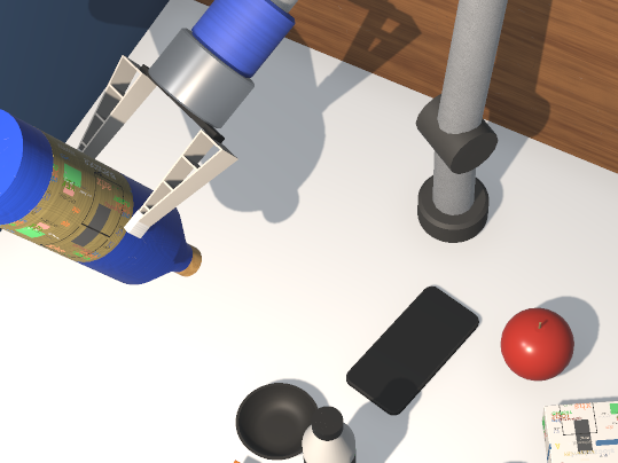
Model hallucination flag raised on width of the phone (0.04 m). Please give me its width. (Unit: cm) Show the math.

Distance from the camera ≈ 195.1 cm
Opposite edges: (388, 328), (437, 372)
Apparent span = √((437 − 388)² + (372 − 328)²) = 66 px
Focal length ≈ 1870 px
Actual span = distance from the camera × apparent span ÷ focal length = 195.1 × 66 ÷ 1870 = 6.9 cm
